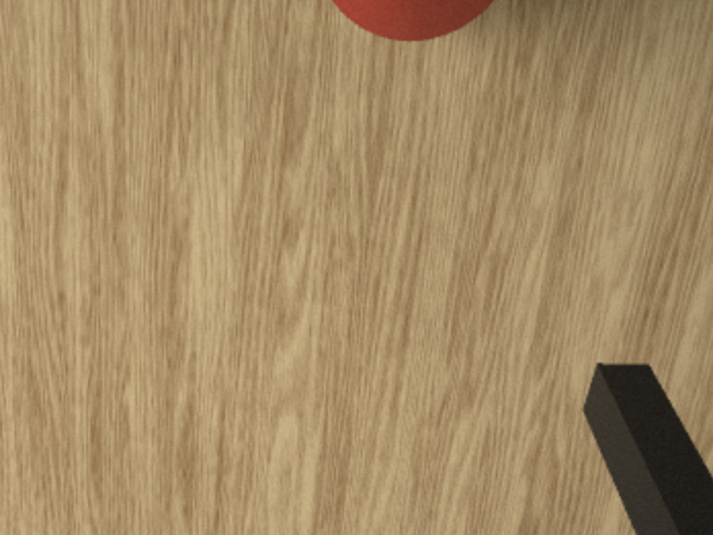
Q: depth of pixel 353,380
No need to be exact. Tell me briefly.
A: It's 43 centimeters away.
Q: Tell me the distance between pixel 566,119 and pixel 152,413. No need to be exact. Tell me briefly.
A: 26 centimeters
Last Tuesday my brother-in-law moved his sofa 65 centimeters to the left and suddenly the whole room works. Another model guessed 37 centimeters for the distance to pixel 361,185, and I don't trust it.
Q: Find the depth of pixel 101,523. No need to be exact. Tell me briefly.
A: 47 centimeters.
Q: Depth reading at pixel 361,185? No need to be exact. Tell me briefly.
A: 40 centimeters or so.
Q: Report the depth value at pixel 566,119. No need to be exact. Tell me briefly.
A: Around 38 centimeters.
